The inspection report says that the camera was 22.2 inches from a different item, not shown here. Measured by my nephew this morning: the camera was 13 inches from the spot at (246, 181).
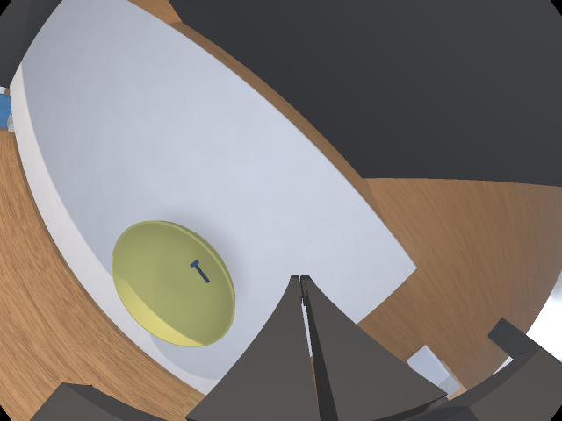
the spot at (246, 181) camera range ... 13 inches
